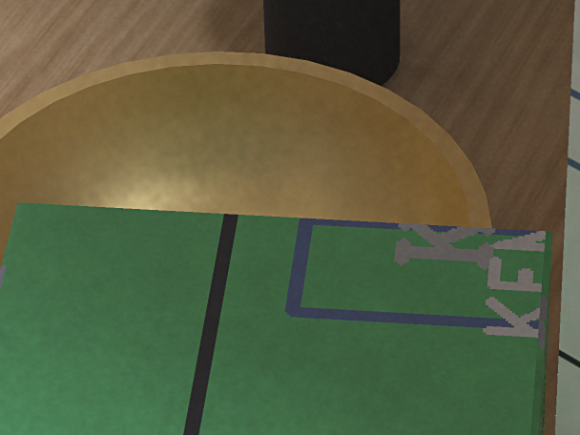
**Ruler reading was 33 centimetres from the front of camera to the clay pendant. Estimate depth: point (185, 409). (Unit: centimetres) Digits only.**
35.6

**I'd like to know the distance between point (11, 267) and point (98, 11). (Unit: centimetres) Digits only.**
16.6

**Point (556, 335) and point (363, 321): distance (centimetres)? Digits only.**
11.3

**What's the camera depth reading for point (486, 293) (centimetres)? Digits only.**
36.9

